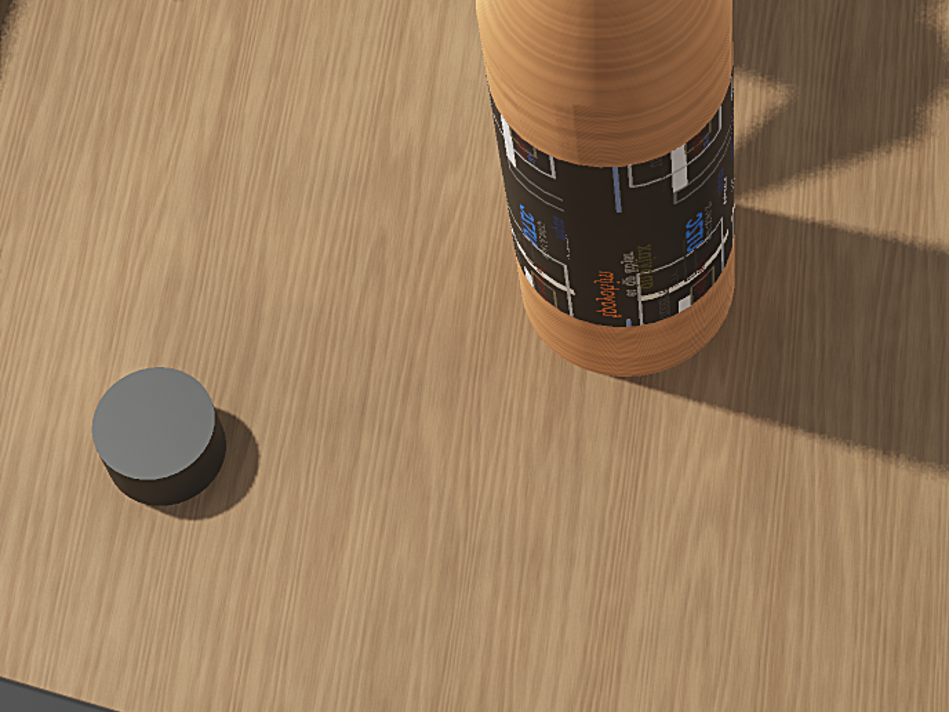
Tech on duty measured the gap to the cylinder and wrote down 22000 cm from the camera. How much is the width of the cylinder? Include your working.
22000 cm can't be right, so I'll go by the picture.
Distance ~ 92.5 cm
Edges: (104, 464), (215, 408)
Apparent size = sqrt((215 - 104)**2 + (464 - 408)**2) = 124 px
Focal length ~ 2750 px
Physical size = distance * apparent size / focal length = 92.5 * 124 / 2750 = 4.2 cm
